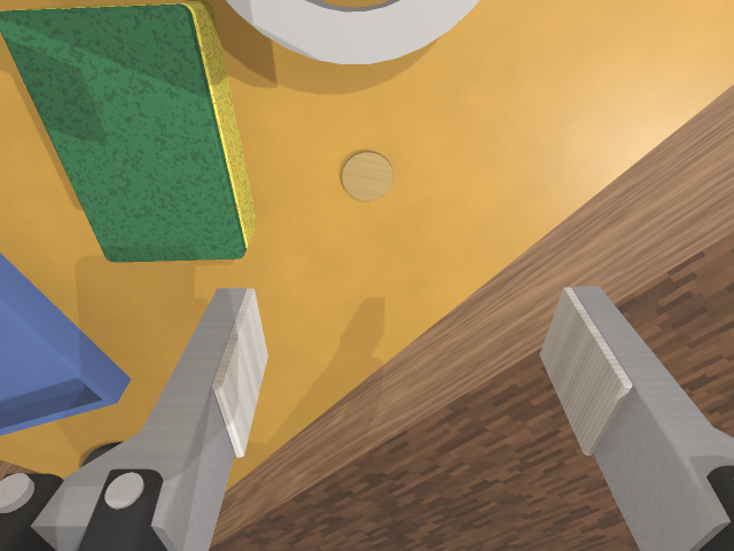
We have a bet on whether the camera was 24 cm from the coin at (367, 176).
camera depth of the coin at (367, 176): 19 cm
